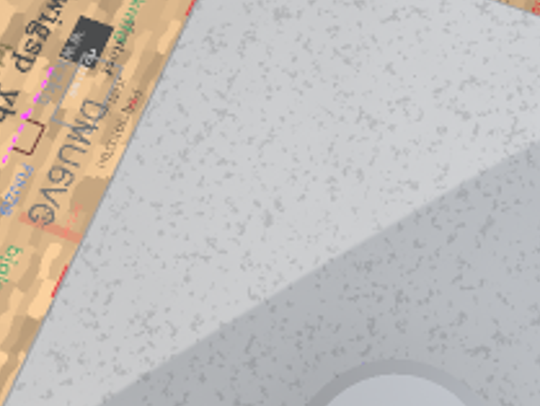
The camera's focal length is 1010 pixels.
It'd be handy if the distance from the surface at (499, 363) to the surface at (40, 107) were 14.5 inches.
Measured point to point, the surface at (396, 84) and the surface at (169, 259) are 4.5 inches apart.
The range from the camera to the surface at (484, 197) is 15.3 inches.
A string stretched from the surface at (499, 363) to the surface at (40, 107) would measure 38.5 inches.
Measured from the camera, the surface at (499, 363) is 14.7 inches away.
